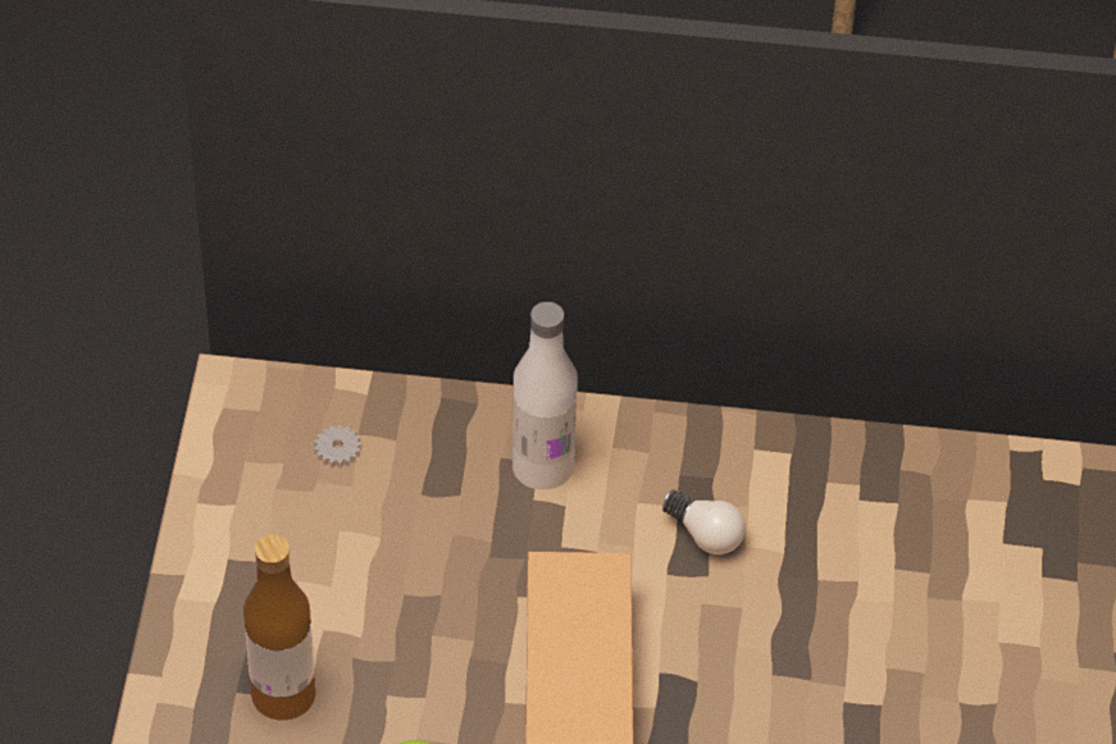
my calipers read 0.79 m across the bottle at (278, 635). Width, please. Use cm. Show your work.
0.79 m can't be right, so I'll go by the picture.
Distance from the camera ≈ 308.1 cm
Edge pixels: (245, 630), (310, 625)
Apparent size = √((310 - 245)² + (630 - 625)²) = 65 px
Focal length ≈ 3440 px
Physical size = distance from the camera · apparent size / focal length = 308.1 · 65 / 3440 = 5.8 cm
